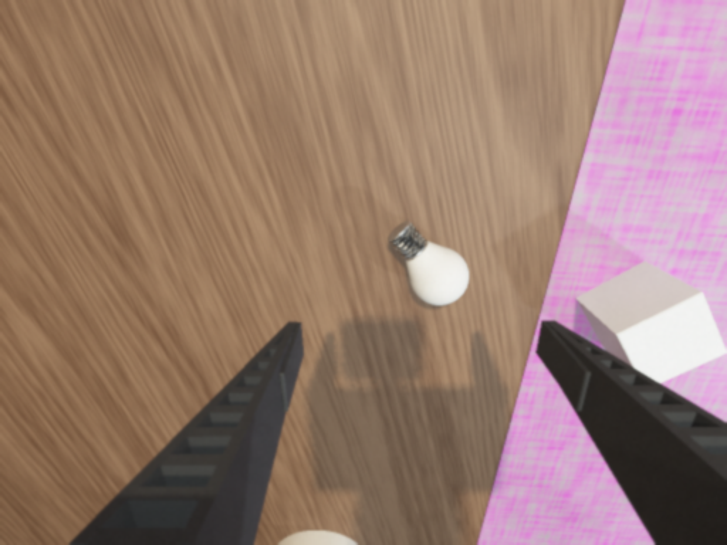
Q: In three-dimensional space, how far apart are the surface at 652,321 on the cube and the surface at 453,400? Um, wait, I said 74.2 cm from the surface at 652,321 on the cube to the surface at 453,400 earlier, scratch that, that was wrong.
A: 13.8 cm
